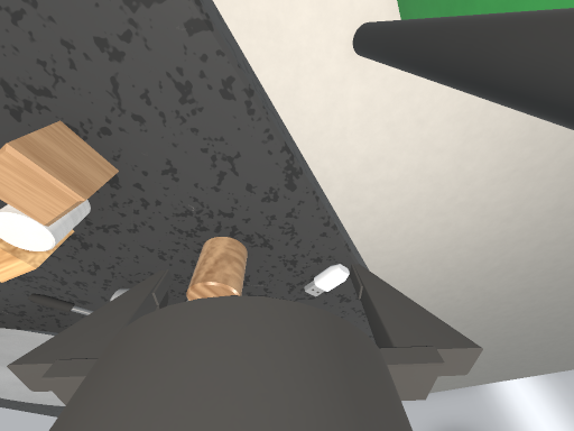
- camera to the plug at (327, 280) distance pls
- Depth: 165 mm.
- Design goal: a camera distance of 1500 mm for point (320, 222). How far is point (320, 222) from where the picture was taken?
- 142 mm, roughly.
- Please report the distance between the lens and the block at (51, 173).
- 89 mm, roughly.
